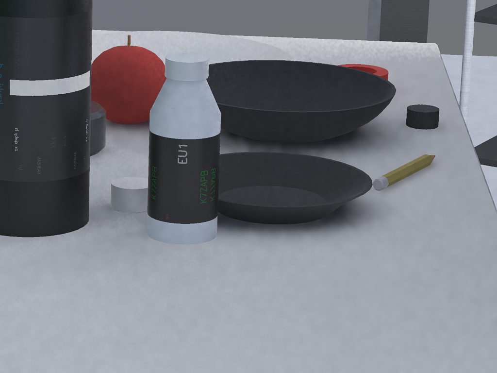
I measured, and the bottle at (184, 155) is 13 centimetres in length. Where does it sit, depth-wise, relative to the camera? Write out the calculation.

Physical size ≈ 13.0 cm (as stated)
Endpoints: (181, 244), (186, 52)
Apparent size = √((186 − 181)² + (244 − 52)²) = 192 px
Focal length ≈ 2040 px
Distance from the camera = focal length × physical size ÷ apparent size = 2040 × 13.0 ÷ 192 = 138.1 cm
